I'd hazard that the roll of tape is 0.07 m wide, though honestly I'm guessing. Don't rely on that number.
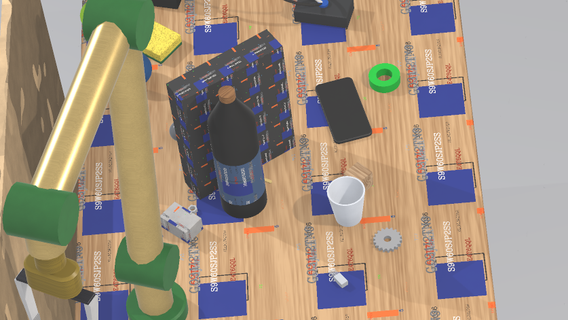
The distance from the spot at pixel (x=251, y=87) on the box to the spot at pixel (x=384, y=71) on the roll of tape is 0.39 m.
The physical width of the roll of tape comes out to 0.06 m.
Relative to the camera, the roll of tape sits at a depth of 4.43 m.
